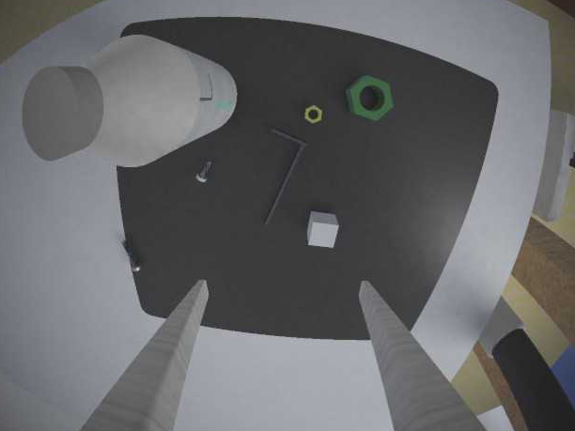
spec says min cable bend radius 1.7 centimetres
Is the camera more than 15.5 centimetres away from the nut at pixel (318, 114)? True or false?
True

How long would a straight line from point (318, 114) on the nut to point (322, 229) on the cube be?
I get 9.6 centimetres.

